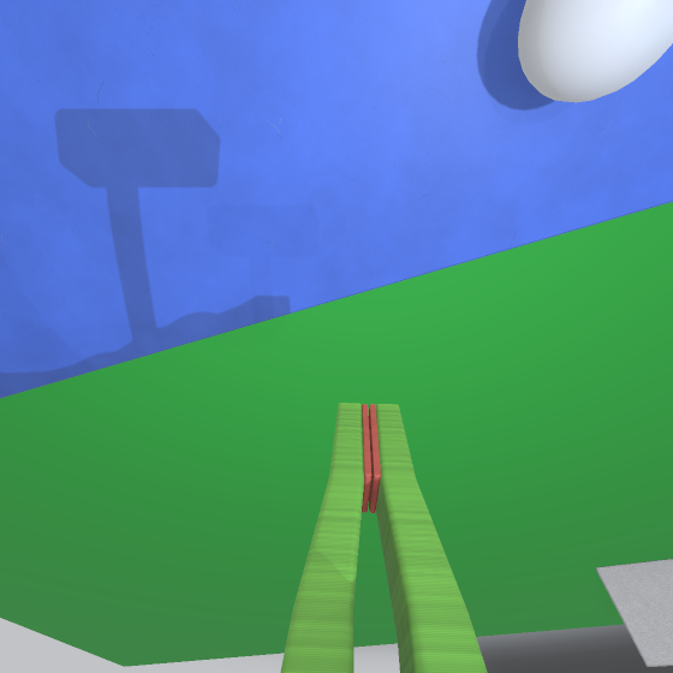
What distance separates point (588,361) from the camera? 54.5 inches
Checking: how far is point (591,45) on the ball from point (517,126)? 2.8 inches
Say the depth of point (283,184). 9.4 inches
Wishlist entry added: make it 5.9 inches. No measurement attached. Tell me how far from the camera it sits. 9.4 inches
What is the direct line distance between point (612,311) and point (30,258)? 61.6 inches
